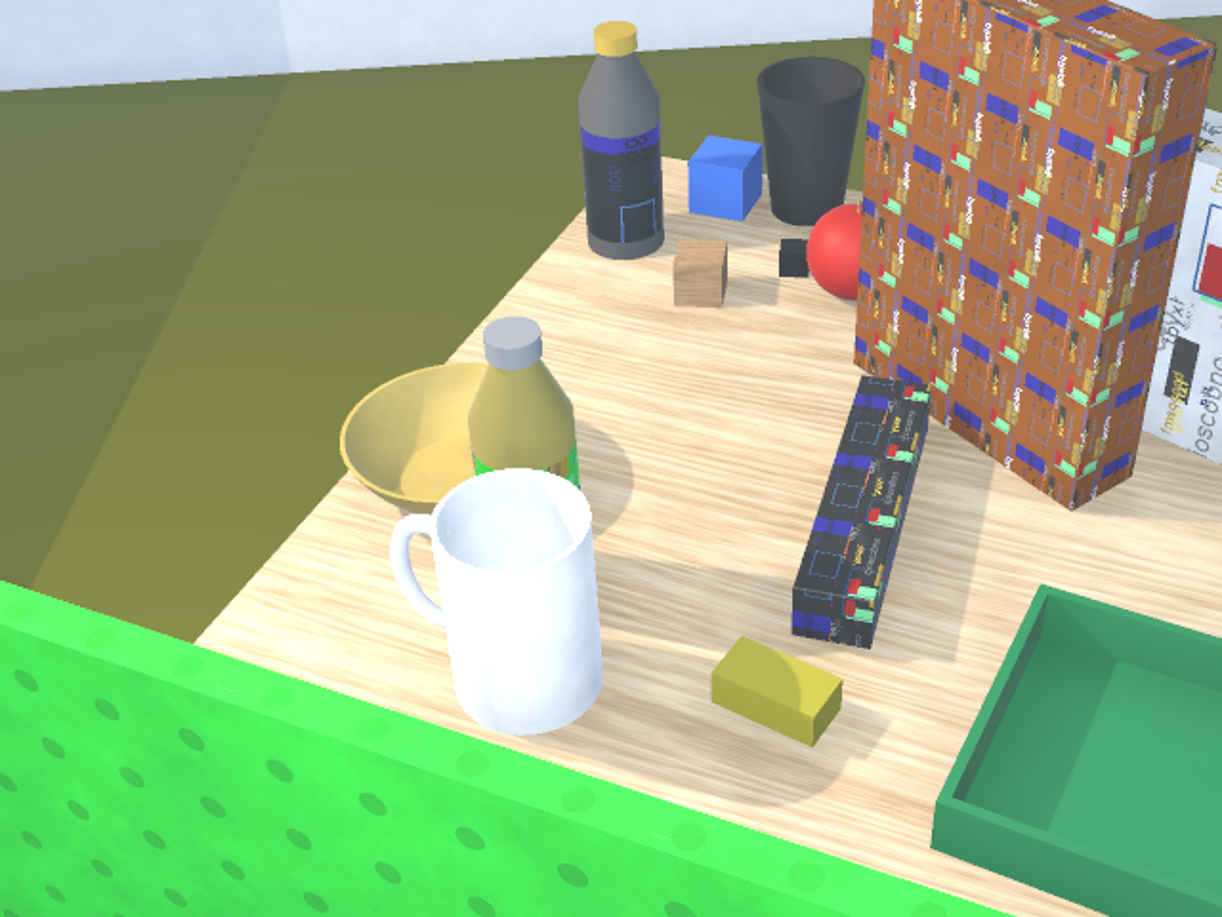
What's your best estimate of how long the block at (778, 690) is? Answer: 6.5 cm
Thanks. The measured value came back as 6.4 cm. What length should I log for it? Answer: 6.4 cm
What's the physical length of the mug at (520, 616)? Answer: 13.7 cm
